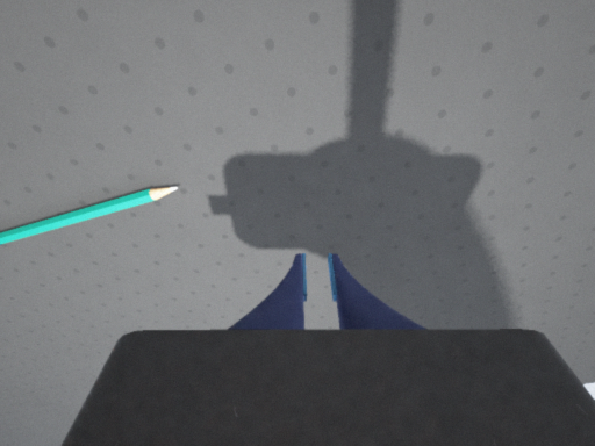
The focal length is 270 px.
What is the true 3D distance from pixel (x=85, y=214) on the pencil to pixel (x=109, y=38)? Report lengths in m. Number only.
0.096

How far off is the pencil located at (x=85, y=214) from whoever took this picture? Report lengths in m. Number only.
0.155

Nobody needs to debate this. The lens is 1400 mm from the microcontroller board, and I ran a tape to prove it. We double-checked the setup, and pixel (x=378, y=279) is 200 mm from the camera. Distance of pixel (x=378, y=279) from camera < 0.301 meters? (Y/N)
Y

